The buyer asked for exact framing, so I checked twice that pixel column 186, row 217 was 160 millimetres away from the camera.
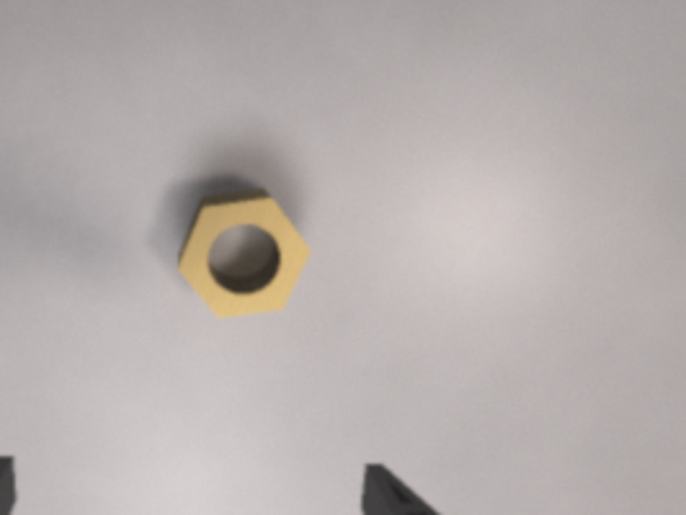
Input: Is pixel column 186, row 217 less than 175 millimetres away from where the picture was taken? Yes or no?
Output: Yes
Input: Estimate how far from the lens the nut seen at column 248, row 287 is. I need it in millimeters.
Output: Roughly 159 millimetres
